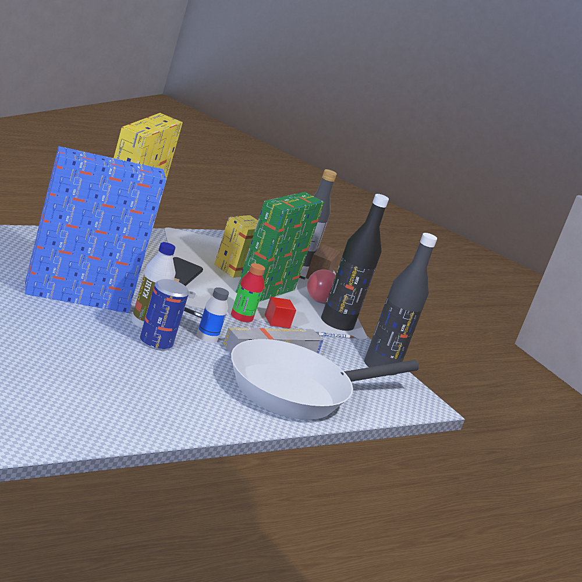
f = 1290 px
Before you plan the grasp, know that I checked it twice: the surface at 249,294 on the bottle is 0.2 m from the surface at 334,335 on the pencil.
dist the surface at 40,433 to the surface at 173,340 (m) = 0.4
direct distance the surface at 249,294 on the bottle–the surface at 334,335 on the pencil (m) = 0.2
